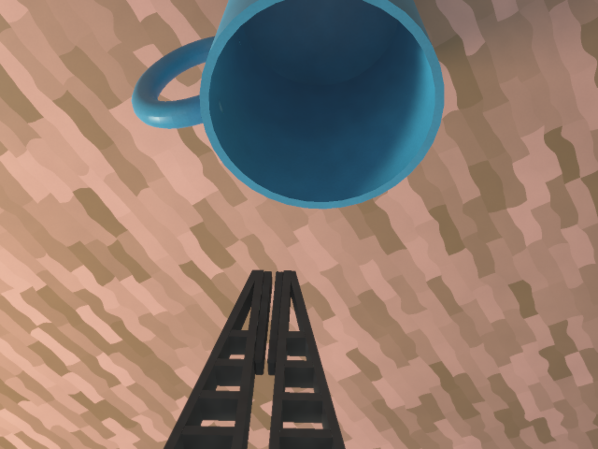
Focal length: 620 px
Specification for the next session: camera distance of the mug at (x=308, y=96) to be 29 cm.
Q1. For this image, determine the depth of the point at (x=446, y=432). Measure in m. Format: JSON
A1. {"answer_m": 0.477}

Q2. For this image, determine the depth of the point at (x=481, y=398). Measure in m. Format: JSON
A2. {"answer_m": 0.452}

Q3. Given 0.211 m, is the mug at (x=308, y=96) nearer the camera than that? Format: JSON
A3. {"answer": false}

